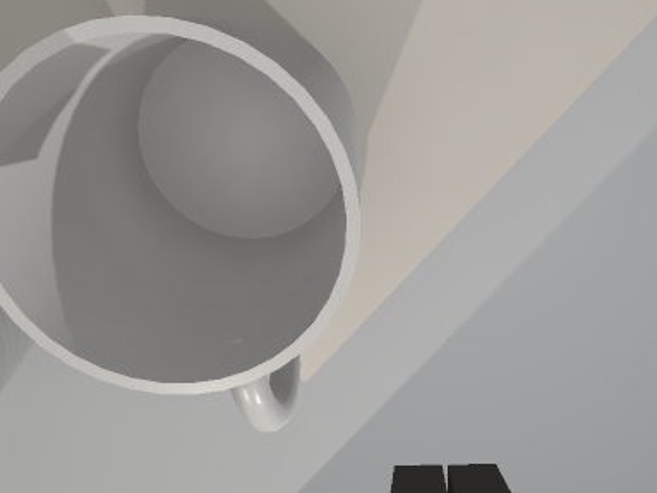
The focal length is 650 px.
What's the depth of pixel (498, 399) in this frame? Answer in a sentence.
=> The camera is separated from pixel (498, 399) by 1.267 metres.
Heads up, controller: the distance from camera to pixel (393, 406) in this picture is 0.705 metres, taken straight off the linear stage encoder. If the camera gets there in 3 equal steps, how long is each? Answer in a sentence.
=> That comes to 0.235 metres.
